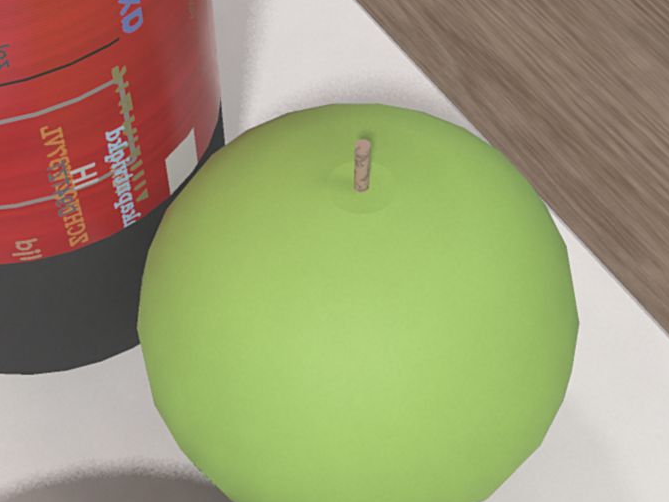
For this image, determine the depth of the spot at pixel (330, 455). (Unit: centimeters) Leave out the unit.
20.1

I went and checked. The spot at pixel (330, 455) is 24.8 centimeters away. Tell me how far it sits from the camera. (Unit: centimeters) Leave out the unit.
24.8

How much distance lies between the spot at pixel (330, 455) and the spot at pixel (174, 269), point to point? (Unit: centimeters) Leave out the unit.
5.1

